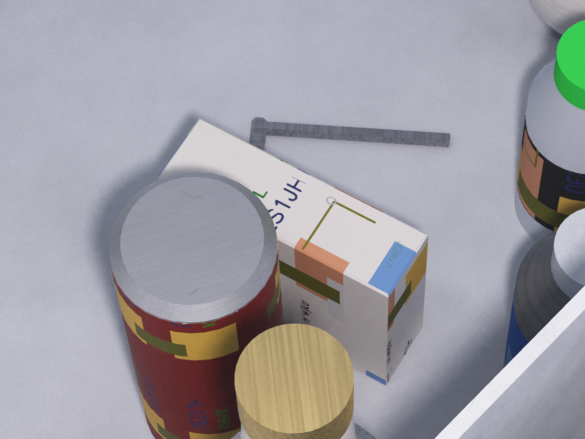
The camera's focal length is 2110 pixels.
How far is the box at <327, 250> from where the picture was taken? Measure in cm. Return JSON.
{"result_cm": 71.9}
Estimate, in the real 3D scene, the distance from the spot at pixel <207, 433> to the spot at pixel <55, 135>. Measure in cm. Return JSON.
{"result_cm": 16.2}
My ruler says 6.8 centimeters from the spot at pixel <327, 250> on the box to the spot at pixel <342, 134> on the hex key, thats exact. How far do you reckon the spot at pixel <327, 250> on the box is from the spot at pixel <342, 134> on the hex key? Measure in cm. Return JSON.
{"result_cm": 6.8}
